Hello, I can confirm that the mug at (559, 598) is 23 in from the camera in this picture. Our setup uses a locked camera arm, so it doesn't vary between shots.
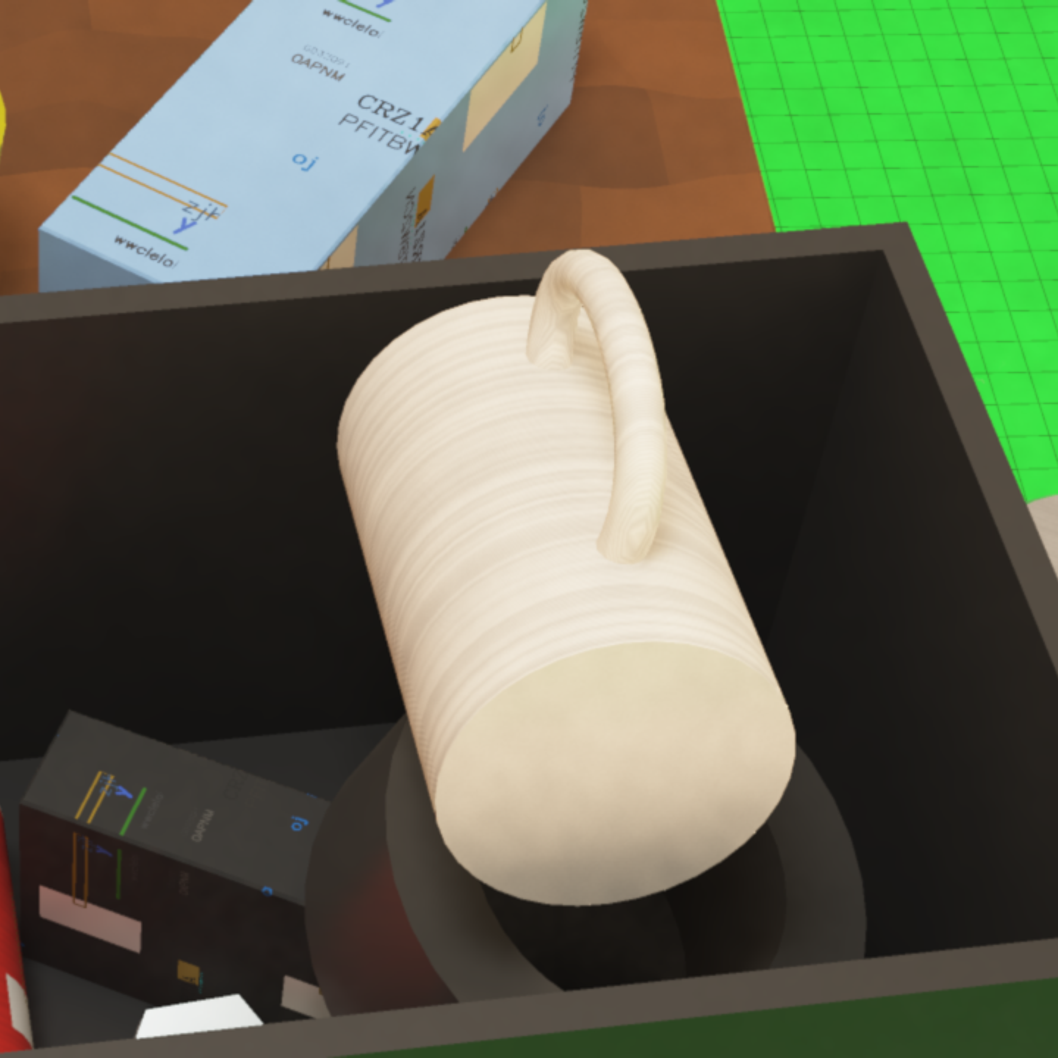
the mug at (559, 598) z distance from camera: 23 in
